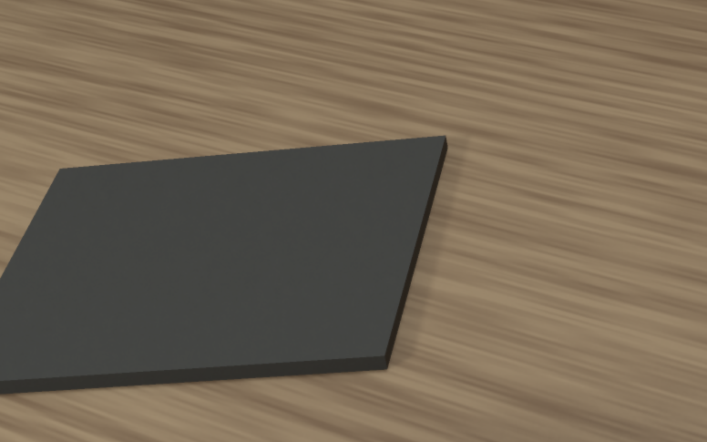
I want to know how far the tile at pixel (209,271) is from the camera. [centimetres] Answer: 49.6 cm.
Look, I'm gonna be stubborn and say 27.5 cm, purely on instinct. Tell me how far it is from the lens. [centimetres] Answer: 49.6 cm.
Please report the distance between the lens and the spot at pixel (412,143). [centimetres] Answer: 52.9 cm.
